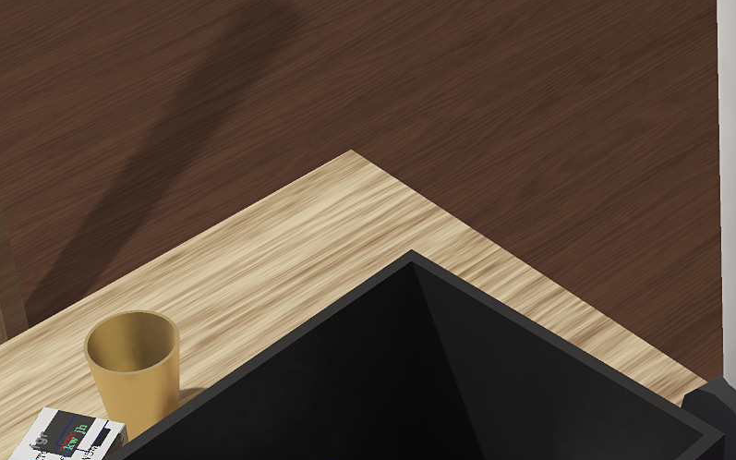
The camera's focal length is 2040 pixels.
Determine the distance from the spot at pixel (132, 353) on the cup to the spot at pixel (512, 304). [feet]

1.1

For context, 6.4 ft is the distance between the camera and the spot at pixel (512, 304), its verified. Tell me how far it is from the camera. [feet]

6.4

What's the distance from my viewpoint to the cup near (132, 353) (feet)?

6.1

